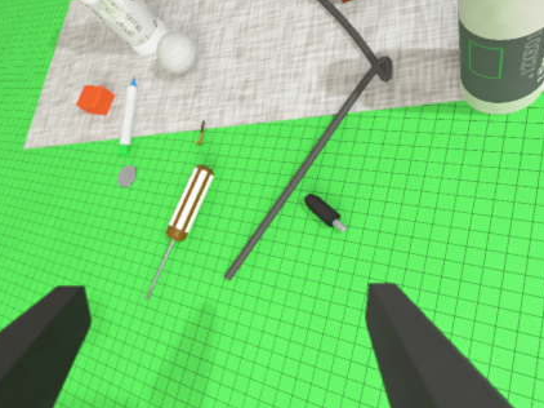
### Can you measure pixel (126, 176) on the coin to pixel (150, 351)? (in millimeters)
173 millimetres

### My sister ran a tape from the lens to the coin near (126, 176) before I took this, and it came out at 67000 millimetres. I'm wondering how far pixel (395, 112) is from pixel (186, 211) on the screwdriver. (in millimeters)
185 millimetres

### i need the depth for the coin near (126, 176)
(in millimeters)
67000 millimetres can't be right. It looks like about 418 millimetres.

